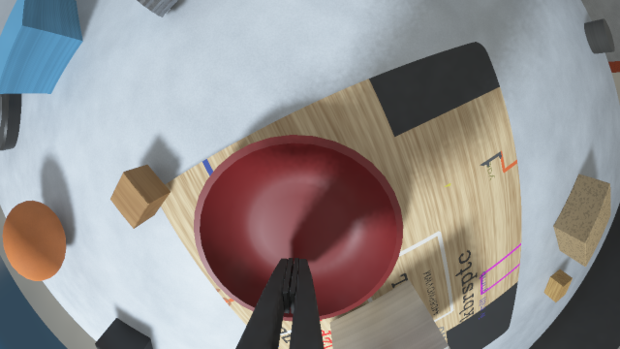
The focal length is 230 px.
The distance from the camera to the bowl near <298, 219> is 105 mm.
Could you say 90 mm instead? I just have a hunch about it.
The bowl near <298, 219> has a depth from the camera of 105 mm.
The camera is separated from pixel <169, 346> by 137 mm.
